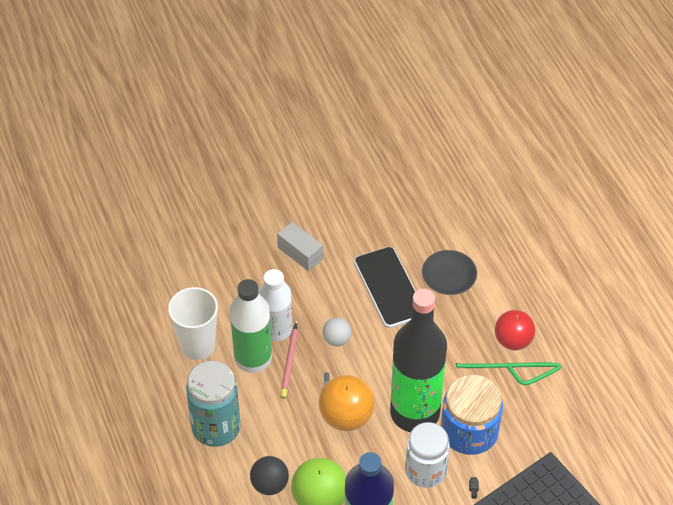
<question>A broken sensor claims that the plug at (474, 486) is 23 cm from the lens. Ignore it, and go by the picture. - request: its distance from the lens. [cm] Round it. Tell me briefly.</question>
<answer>Depth: 232 cm.</answer>
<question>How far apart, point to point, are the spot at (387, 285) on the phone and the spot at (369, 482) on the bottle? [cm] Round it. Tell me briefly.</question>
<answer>About 47 cm, straight-line.</answer>
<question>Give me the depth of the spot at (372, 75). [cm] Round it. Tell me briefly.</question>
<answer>Around 282 cm.</answer>
